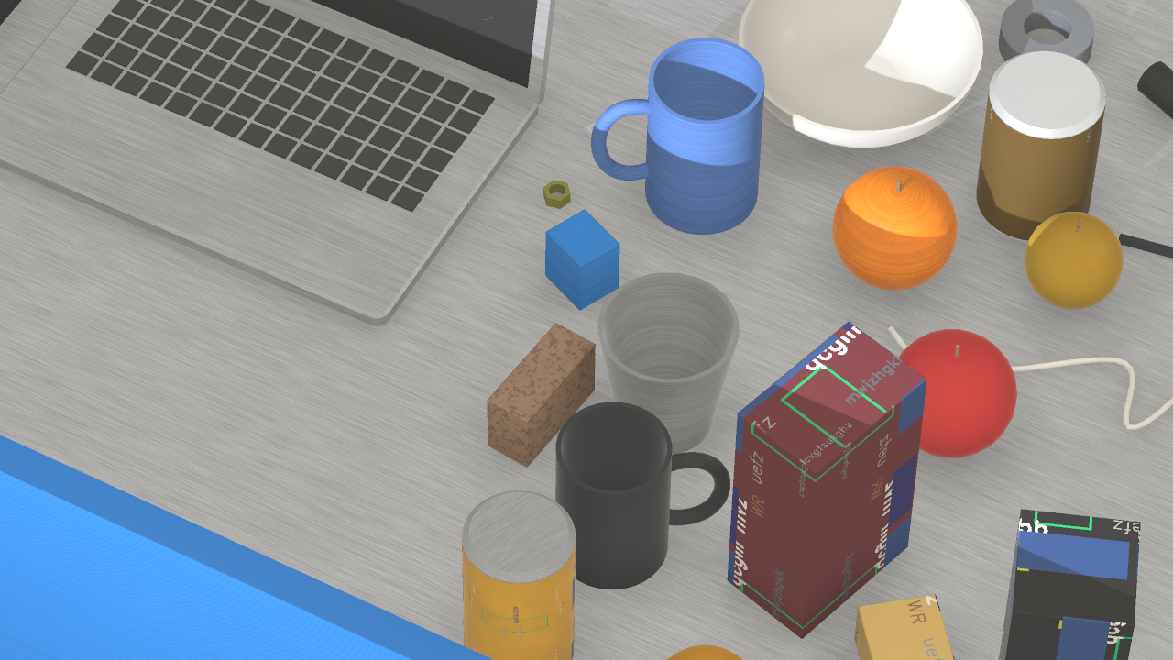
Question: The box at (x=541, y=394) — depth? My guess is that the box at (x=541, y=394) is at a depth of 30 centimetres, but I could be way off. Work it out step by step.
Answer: Actual span: about 8.9 cm
Edge pixels: (494, 448), (588, 340)
Apparent span = sqrt((588 - 494)^2 + (448 - 340)^2) = 143 px
Focal length: about 4450 px
Depth = focal length * actual span / apparent span = 4450 * 8.9 / 143 = 277.0 cm
